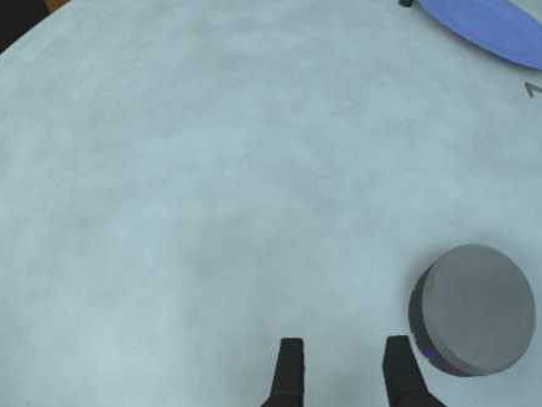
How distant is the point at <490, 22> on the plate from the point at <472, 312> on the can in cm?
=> approximately 45.9 cm
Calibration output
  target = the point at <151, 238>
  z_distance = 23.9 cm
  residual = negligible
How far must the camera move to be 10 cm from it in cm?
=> 13.9 cm
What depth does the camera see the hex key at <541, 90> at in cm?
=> approximately 31.1 cm
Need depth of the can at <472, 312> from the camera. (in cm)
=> approximately 16.4 cm
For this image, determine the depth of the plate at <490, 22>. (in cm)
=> approximately 38.8 cm
